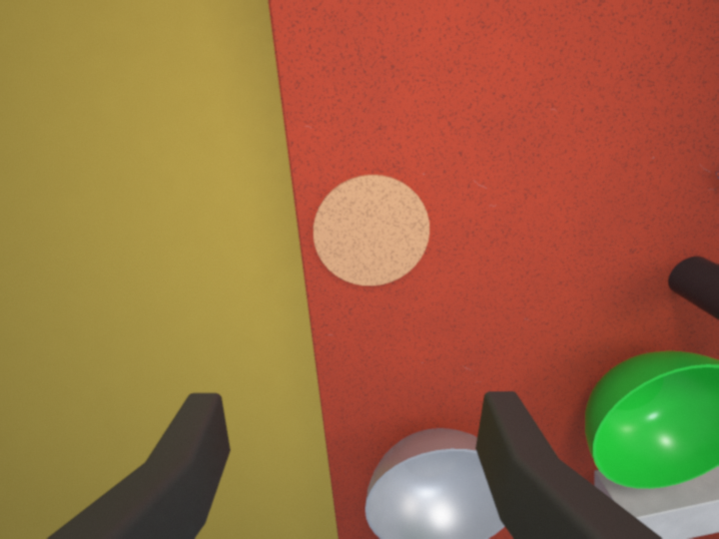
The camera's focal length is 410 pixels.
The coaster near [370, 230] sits 35.5cm from the camera.
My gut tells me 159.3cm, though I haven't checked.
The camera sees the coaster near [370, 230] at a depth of 35.5cm.
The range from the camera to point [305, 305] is 139.3cm.
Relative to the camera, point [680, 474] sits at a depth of 42.9cm.
